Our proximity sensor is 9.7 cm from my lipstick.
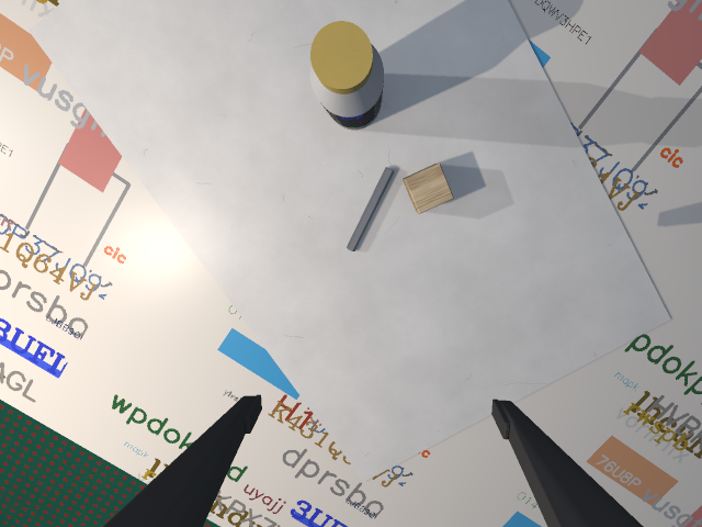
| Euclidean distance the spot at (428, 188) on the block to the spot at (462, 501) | 31.1 cm |
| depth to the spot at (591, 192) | 31.4 cm |
